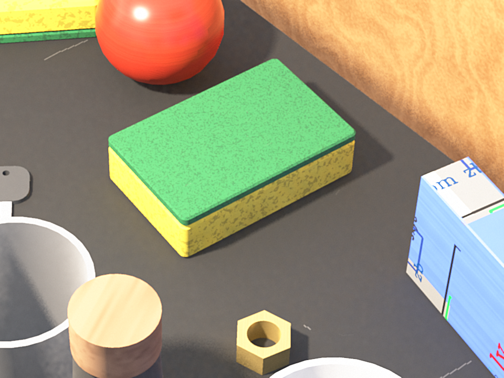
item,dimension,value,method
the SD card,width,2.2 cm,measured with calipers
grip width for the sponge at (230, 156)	7.8 cm
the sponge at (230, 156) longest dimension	11.7 cm
